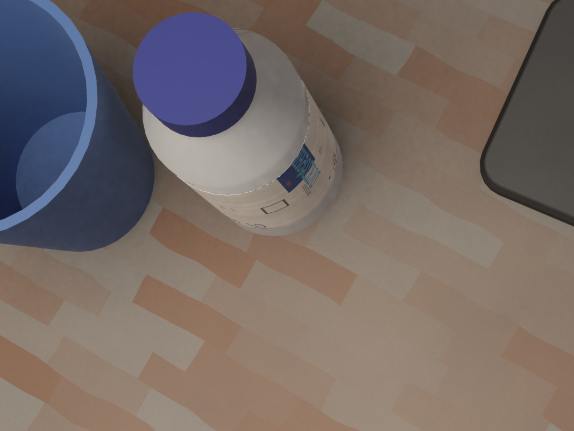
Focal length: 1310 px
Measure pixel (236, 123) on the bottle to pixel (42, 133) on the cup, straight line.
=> approximately 14 cm
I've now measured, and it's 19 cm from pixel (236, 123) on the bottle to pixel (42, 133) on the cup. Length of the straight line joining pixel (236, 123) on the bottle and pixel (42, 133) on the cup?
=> 19 cm
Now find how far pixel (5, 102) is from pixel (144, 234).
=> approximately 8.9 cm
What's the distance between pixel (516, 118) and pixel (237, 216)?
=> approximately 13.4 cm
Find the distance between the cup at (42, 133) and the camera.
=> approximately 63.4 cm
